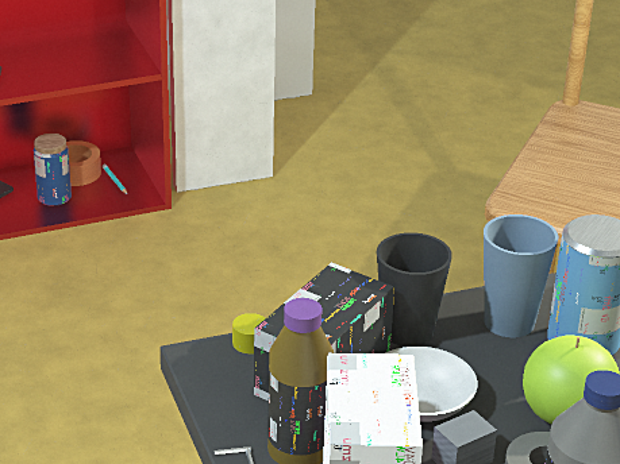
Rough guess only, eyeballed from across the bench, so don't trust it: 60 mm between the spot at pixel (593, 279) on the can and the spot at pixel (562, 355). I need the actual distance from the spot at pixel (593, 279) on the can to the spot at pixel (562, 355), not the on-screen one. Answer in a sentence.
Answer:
From the spot at pixel (593, 279) on the can to the spot at pixel (562, 355) it is 92 mm.
